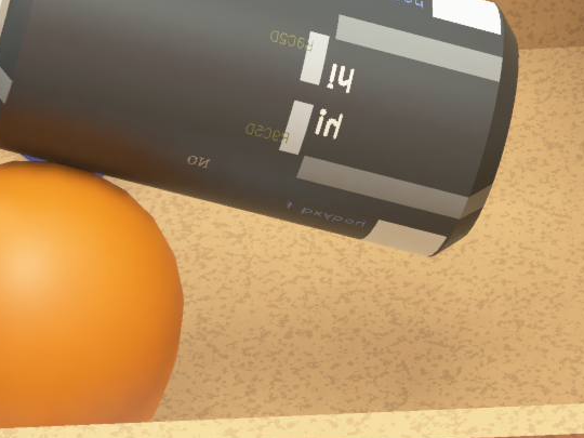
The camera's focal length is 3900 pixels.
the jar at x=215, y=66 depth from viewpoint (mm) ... 931
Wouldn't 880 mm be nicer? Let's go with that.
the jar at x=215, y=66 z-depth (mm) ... 931
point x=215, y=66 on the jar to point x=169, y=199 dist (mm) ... 198
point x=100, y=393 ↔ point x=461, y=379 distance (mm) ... 147
